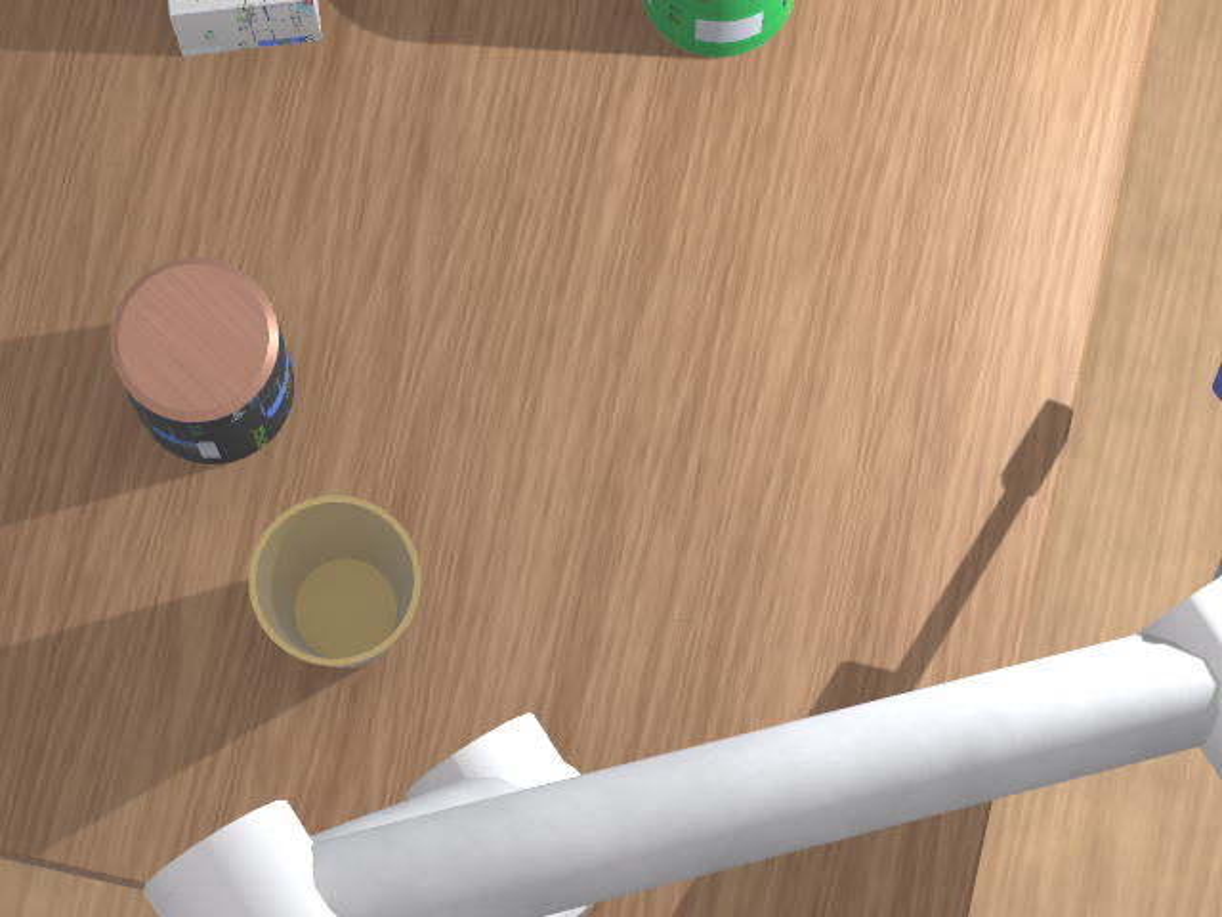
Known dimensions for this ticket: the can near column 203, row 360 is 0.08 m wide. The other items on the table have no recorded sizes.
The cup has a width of 0.08 m.
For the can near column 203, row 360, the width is 0.08 m.
